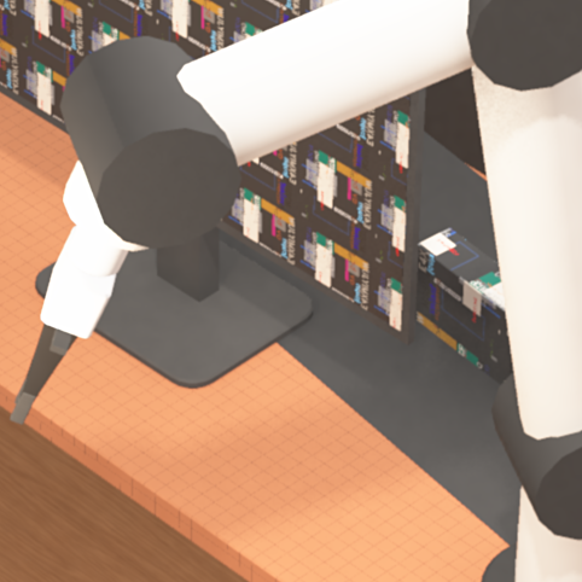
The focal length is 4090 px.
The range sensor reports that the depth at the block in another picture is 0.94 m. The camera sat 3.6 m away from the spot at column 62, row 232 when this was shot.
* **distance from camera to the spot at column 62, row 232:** 3.6 m.
